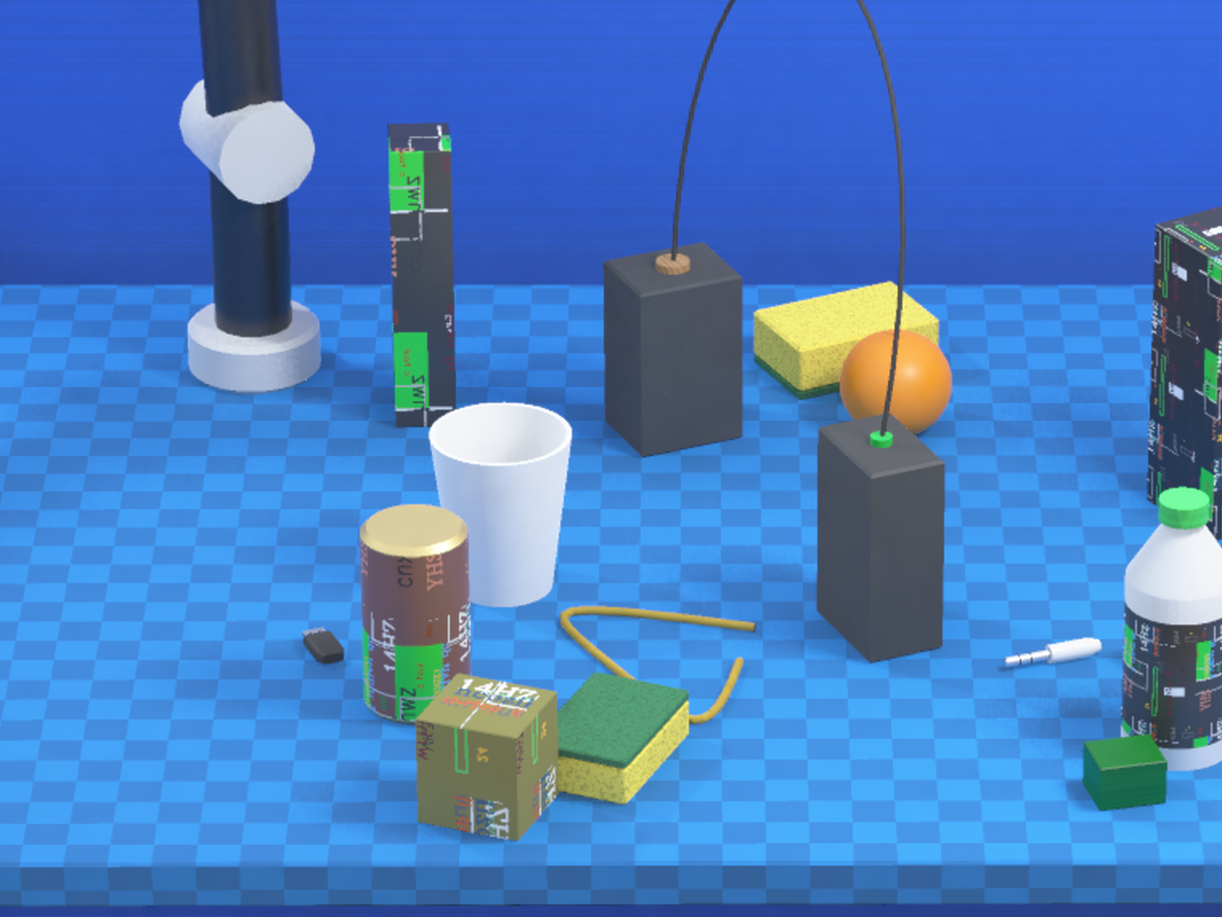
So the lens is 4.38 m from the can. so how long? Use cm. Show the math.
Distance ≈ 438.0 cm (as stated)
Edges: (413, 504), (418, 715)
Apparent size = √((418 − 413)² + (715 − 504)²) = 211 px
Focal length ≈ 7180 px
True size = distance × apparent size ÷ focal length = 438.0 × 211 ÷ 7180 = 12.9 cm
